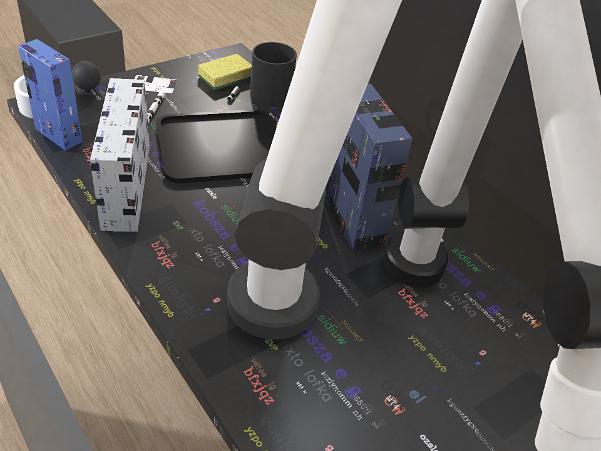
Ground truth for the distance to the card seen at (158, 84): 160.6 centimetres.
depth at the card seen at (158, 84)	160.6 centimetres
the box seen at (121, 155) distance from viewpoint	113.3 centimetres
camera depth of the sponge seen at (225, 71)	161.5 centimetres
